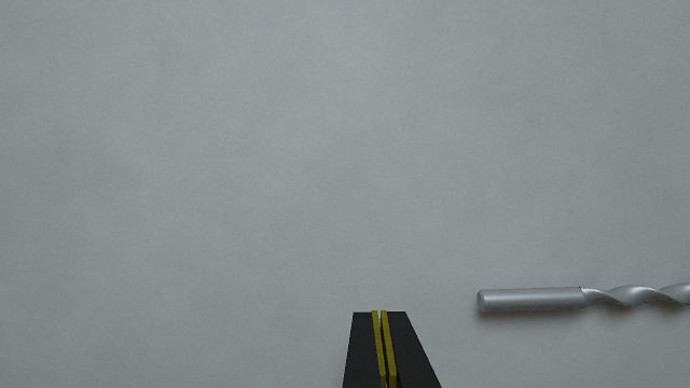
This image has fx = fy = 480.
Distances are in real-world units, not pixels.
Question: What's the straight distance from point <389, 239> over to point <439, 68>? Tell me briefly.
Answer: 5.7cm

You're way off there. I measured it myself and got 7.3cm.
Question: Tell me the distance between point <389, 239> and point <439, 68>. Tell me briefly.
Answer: I get 7.3cm.

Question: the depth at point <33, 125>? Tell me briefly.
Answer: That's 18.9cm.

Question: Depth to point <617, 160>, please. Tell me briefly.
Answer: That's 19.7cm.

